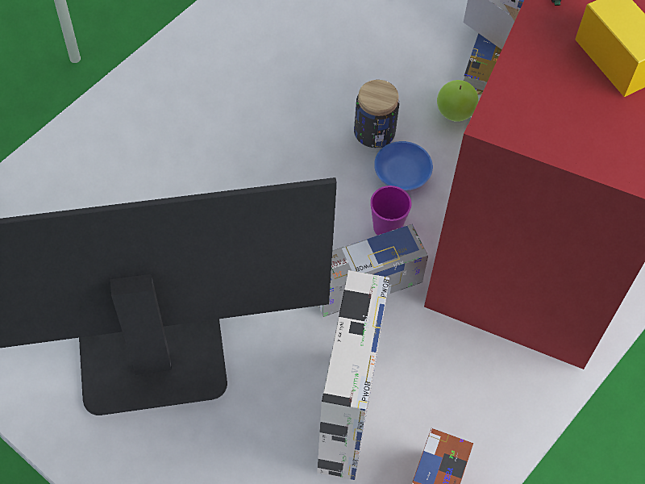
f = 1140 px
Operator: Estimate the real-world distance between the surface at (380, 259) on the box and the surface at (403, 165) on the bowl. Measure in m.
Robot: 0.25
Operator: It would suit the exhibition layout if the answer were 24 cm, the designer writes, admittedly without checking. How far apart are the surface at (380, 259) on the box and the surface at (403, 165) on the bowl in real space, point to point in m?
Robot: 0.25
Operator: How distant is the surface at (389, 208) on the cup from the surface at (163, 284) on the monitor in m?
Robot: 0.48
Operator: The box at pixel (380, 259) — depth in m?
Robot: 1.76
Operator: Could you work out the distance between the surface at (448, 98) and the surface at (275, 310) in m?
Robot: 0.53
